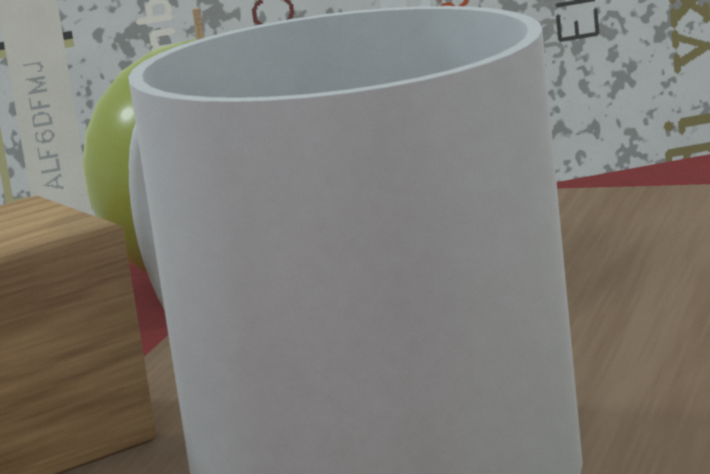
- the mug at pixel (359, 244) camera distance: 392 mm
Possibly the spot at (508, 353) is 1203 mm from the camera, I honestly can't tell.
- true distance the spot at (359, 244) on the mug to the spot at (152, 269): 115 mm
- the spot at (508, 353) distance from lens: 410 mm
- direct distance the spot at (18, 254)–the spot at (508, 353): 126 mm
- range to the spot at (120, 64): 894 mm
